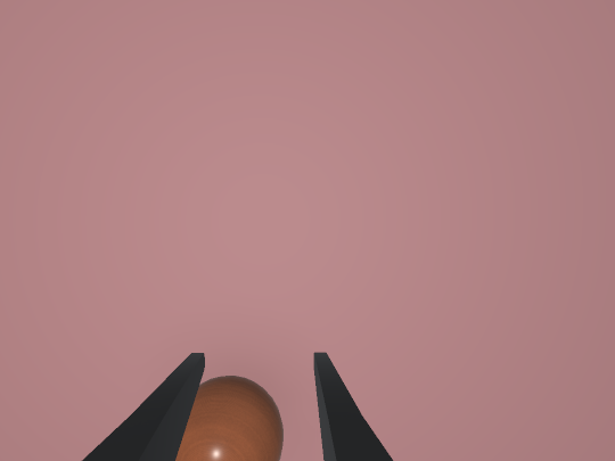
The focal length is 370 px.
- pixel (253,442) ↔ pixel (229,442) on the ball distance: 0.011m
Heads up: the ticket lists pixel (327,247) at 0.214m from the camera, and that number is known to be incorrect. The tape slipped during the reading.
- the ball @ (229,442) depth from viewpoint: 0.156m
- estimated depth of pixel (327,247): 0.199m
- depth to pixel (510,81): 0.19m
